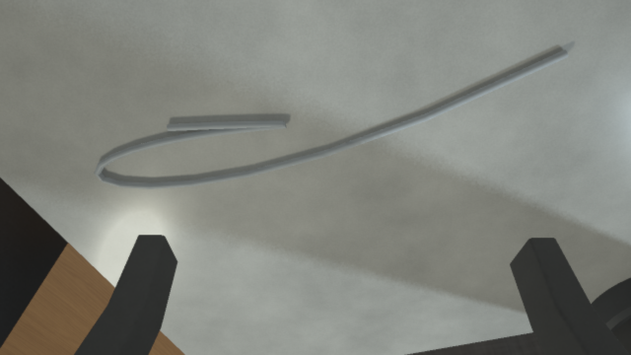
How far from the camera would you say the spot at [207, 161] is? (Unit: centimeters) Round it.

21cm.

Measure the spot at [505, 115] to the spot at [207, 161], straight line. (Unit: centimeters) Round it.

15cm

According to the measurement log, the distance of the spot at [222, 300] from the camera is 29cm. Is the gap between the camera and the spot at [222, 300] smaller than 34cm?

yes

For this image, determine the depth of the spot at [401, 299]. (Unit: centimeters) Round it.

Depth: 29cm.

